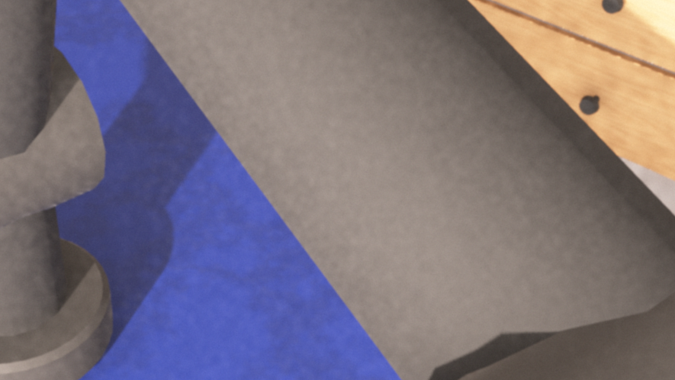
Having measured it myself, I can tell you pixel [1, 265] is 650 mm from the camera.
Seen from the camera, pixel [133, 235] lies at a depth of 812 mm.
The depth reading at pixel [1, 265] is 650 mm.
